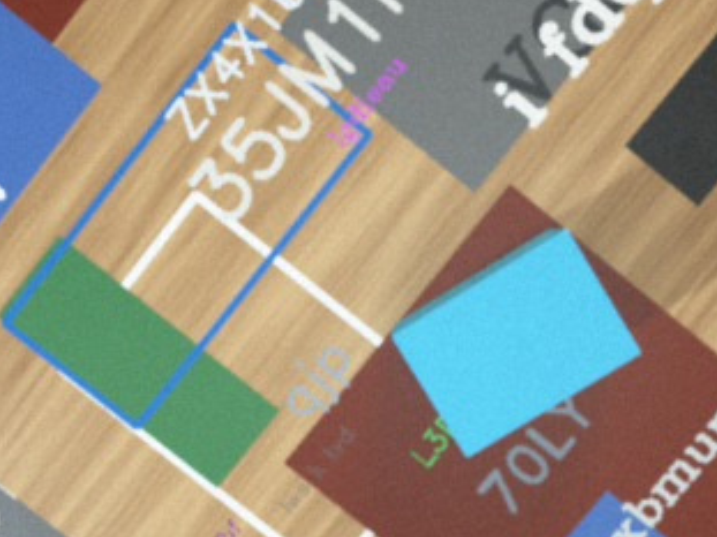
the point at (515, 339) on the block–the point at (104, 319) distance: 3.5 inches
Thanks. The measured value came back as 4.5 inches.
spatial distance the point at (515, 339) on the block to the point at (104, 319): 4.5 inches
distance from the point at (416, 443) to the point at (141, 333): 3.2 inches
